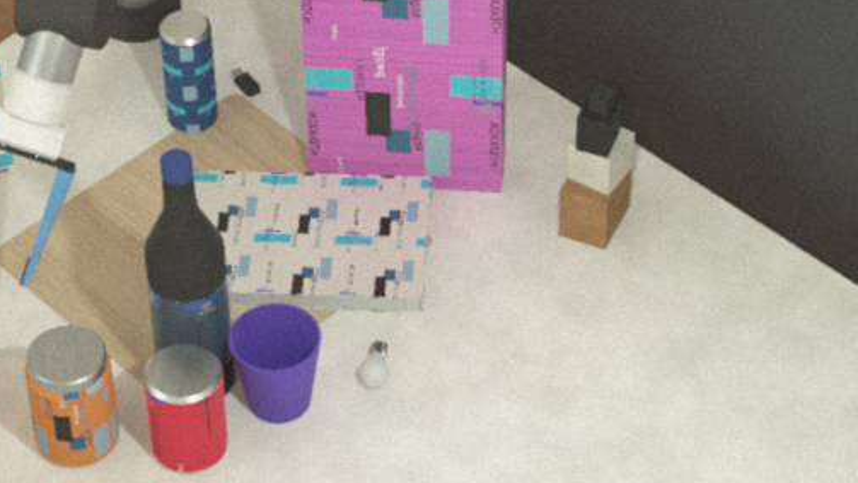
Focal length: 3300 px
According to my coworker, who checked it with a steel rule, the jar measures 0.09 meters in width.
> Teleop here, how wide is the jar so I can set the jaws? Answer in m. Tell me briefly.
0.09 meters wide.
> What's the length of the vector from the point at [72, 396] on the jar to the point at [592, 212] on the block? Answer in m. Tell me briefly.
0.66 meters
